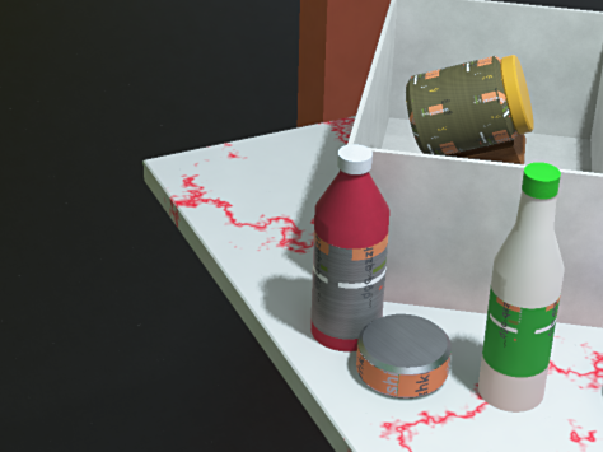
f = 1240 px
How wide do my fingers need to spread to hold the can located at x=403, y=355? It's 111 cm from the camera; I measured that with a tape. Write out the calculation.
Depth = 111.0 cm (your figure)
Edges: (358, 352), (449, 359)
Size in the image = sqrt((449 - 358)**2 + (359 - 352)**2) = 91 px
Actual size = depth * size in the image / focal length = 111.0 * 91 / 1240 = 8.1 cm
